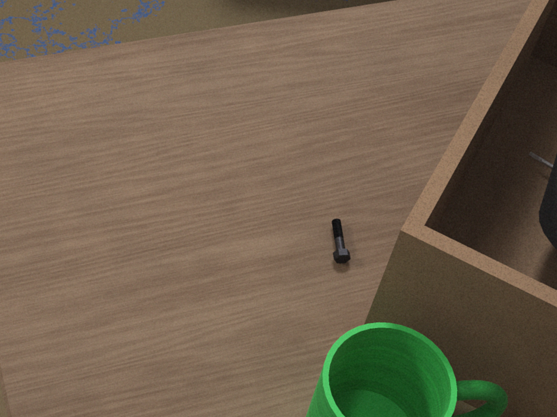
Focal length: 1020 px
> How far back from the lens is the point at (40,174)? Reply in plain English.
Somewhere near 64.6 centimetres.
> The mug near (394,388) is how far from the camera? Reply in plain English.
Around 56.6 centimetres.
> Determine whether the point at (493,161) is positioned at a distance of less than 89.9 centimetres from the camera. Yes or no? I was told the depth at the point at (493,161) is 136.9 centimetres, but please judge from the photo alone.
Yes.
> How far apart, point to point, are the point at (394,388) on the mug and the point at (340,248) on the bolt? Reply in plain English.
My estimate is 10.2 centimetres.
